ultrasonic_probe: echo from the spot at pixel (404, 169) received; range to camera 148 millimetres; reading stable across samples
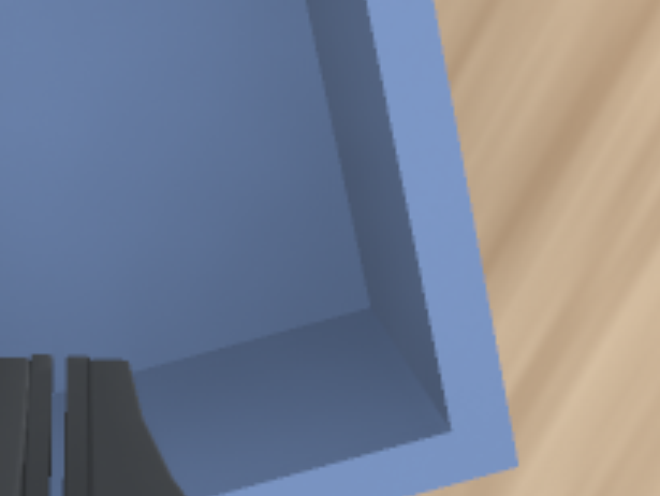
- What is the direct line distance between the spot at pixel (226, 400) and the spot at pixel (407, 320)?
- 22 millimetres.
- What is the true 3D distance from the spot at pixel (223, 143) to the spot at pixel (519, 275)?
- 40 millimetres.
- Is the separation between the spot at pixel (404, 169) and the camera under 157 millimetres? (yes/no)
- Yes.
